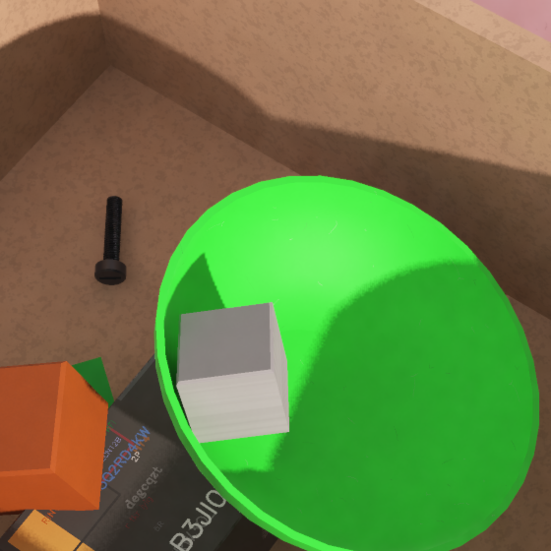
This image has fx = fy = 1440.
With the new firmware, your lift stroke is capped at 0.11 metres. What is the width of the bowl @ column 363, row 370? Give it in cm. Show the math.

Distance ≈ 53.6 cm
Opposite edges: (195, 222), (494, 521)
Apparent size = √((494 − 195)² + (521 − 222)²) = 423 px
True size = distance × apparent size ÷ focal length = 53.6 × 423 ÷ 1440 = 15.7 cm
